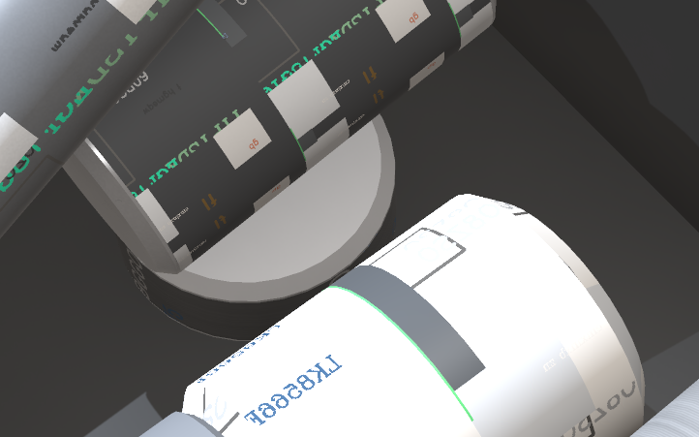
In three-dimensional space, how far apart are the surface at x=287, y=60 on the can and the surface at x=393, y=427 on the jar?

5.1 inches

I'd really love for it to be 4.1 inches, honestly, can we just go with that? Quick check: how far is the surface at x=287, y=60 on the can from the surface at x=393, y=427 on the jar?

5.1 inches

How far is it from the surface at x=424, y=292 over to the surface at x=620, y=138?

7.2 inches

